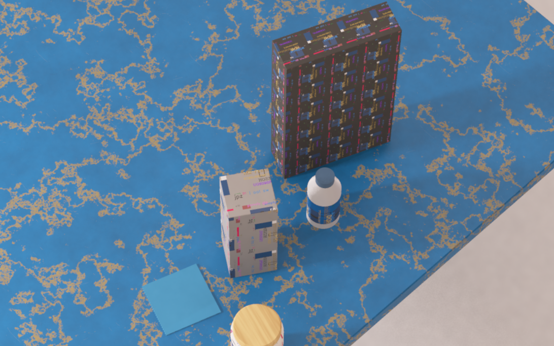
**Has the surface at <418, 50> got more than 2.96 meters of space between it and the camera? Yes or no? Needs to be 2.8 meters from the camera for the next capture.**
yes

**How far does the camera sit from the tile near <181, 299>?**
3.25 meters

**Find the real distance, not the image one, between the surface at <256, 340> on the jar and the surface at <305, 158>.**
0.38 meters

